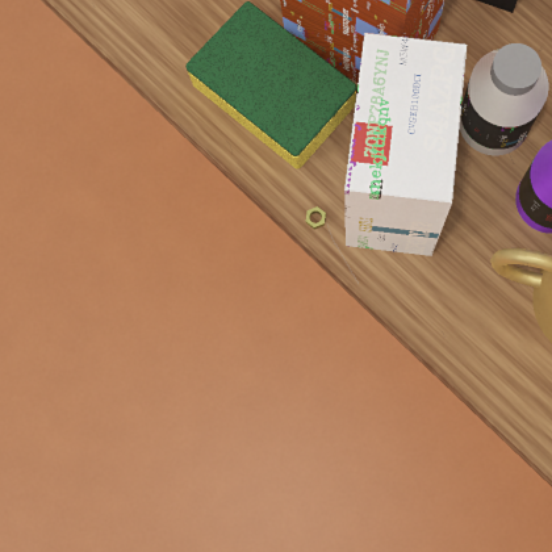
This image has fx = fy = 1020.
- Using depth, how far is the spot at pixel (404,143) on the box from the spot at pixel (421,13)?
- 11 cm
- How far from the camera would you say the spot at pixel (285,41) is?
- 69.3 cm
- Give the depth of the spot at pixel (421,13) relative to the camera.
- 61.7 cm
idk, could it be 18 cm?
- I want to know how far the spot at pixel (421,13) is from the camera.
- 61.7 cm
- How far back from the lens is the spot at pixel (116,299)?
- 160 cm
